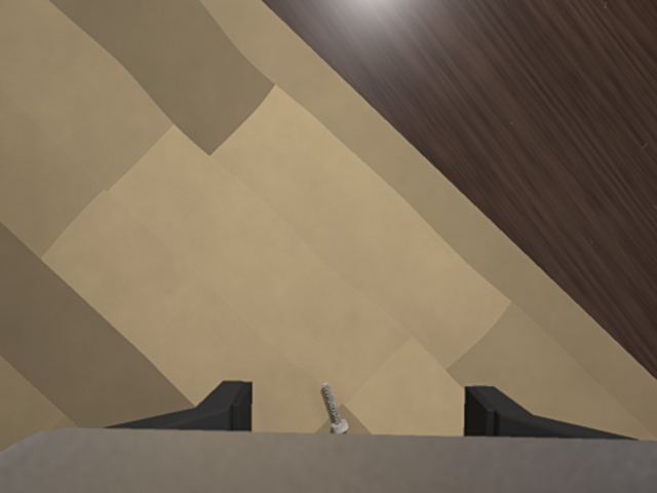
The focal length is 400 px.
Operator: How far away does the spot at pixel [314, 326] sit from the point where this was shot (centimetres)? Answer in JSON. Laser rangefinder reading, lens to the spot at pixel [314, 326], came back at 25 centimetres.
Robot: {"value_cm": 25}
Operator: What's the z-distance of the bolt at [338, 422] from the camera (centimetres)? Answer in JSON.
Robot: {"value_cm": 24.5}
